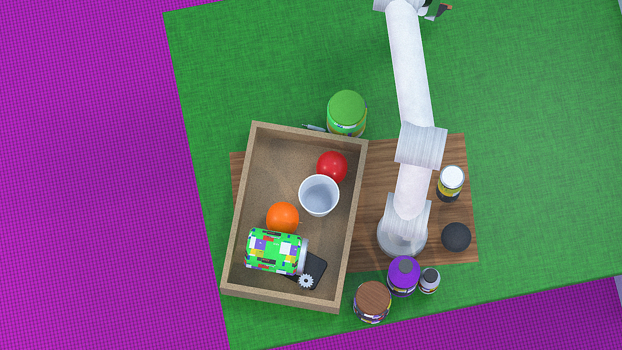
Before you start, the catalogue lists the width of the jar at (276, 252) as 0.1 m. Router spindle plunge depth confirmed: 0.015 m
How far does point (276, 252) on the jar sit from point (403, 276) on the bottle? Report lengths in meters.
0.32 m
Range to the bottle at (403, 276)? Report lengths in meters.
4.15 m
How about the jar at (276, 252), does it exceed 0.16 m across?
no
